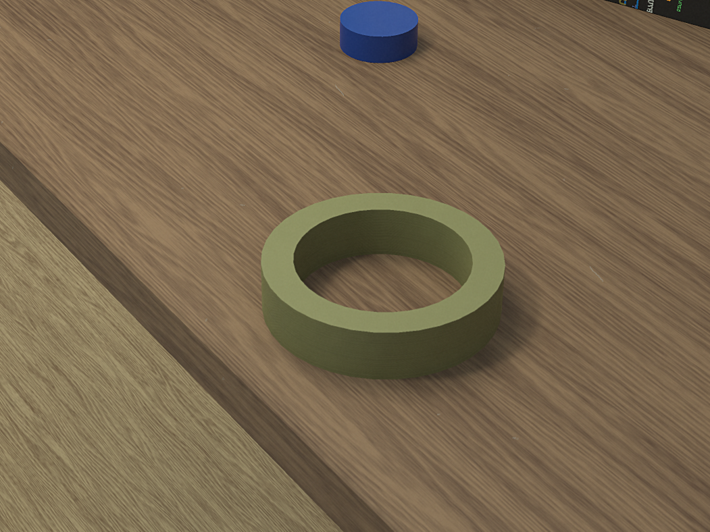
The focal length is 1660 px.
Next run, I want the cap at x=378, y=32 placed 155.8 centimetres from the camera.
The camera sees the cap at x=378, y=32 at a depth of 89 centimetres.
